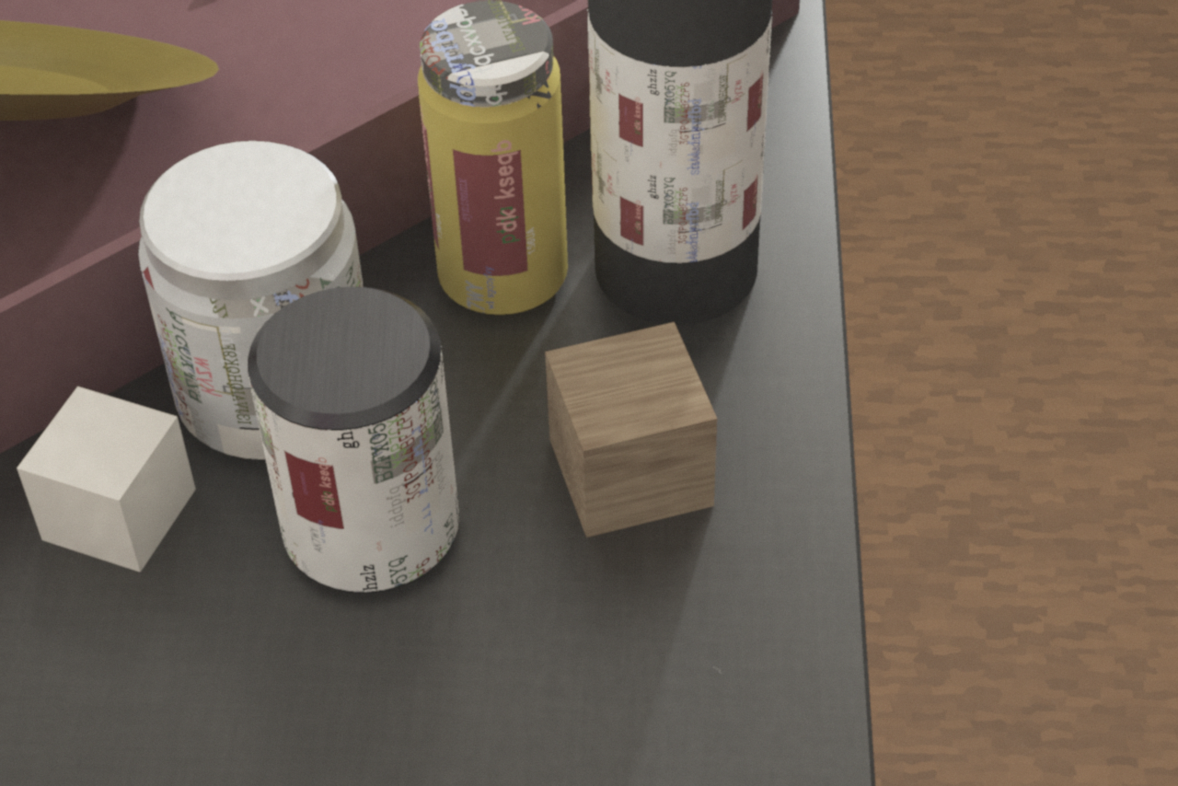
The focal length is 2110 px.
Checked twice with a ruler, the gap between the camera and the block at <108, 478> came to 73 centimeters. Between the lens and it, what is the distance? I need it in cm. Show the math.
Depth = 73.0 cm (from the question)
So the depth is 73.0 cm.
